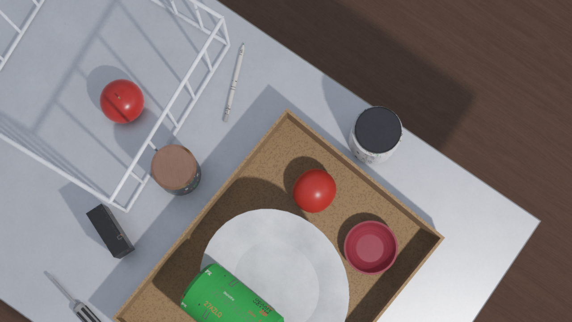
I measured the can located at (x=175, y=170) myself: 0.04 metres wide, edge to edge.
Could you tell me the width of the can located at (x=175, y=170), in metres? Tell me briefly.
0.04 metres
